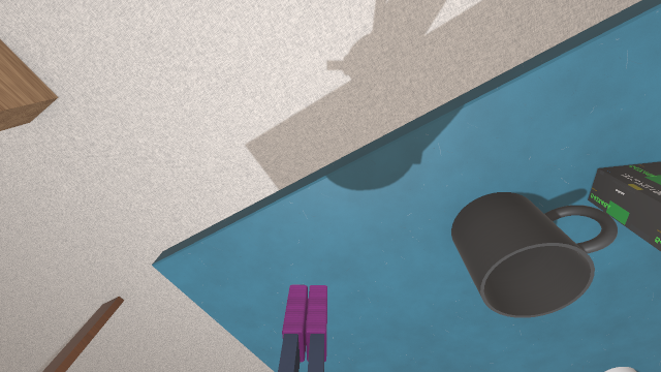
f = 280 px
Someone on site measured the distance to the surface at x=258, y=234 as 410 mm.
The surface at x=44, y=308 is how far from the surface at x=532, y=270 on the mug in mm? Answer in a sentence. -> The Euclidean distance from the surface at x=532, y=270 on the mug to the surface at x=44, y=308 measures 2520 mm.
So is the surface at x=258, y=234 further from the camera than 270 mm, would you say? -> yes
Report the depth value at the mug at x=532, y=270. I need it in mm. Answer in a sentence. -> The mug at x=532, y=270 has a depth from the camera of 360 mm.
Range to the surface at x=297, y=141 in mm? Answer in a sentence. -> The camera sees the surface at x=297, y=141 at a depth of 1135 mm.
